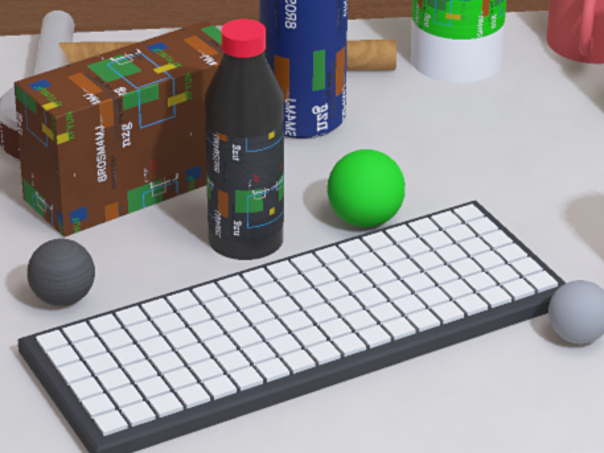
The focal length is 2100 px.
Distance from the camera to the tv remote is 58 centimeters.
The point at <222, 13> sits 322 centimeters from the camera.
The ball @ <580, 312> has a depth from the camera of 139 centimeters.
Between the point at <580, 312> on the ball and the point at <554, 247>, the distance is 13 centimeters.
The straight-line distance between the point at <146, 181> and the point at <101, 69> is 9 centimeters.
